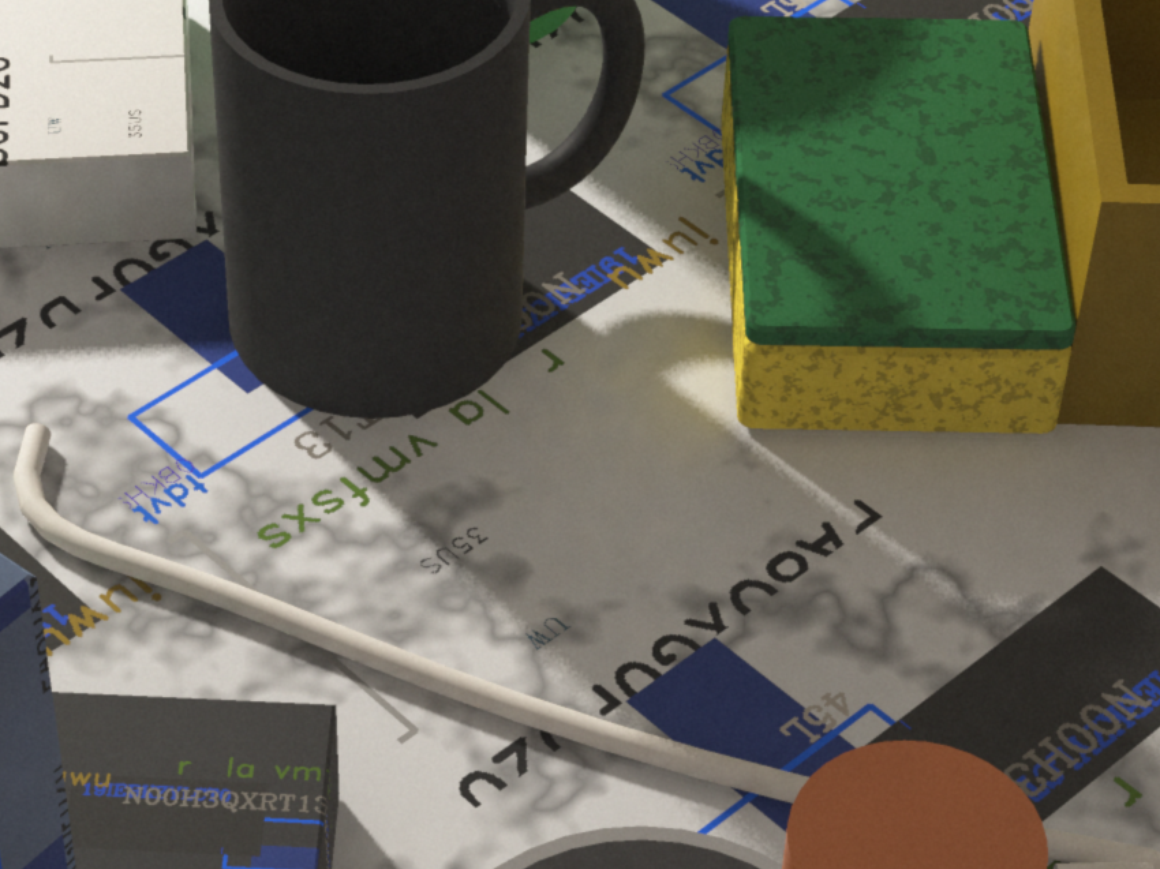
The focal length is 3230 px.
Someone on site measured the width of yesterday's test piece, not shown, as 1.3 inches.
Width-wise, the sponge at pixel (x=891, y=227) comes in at 3 inches.
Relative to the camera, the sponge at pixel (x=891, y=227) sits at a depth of 29.2 inches.
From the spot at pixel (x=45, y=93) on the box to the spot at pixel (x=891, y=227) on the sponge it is 8.1 inches.
